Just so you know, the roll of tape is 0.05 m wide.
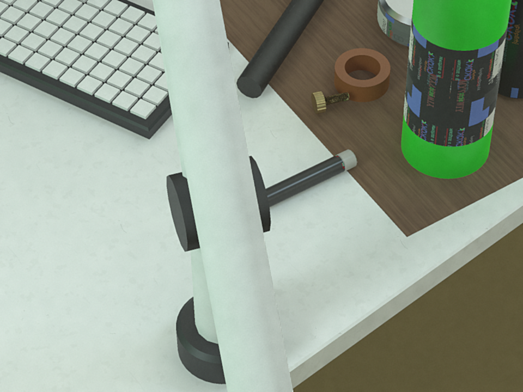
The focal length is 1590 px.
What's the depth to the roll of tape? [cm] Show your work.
Real size = 5.0 cm, as given
Endpoints: (334, 75), (389, 75)
Apparent size = 389 - 334 = 55 px
Depth = focal length * real size / apparent size = 1590 * 5.0 / 55 = 144.5 cm
